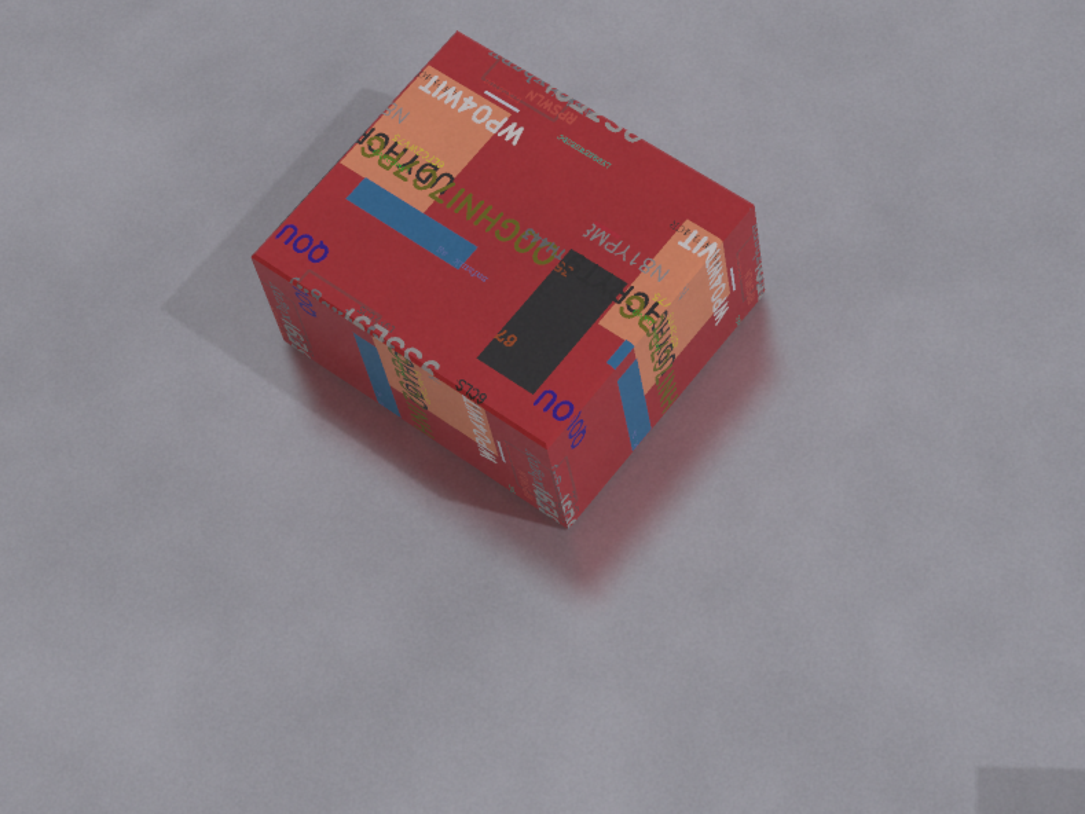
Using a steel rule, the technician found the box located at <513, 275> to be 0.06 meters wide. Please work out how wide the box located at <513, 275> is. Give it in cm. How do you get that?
Real span ≈ 6.0 cm (your figure)
So the width is 6.0 cm.
